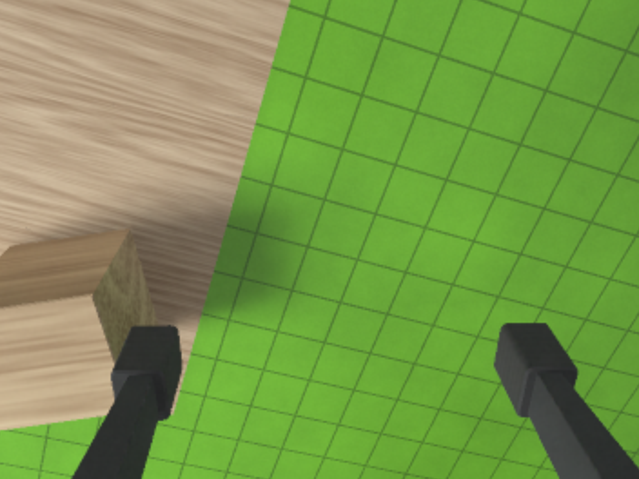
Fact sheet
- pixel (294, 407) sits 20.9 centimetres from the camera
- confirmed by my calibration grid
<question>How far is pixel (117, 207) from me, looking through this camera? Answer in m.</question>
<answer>0.167 metres</answer>
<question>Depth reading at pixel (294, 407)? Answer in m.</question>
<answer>0.209 metres</answer>
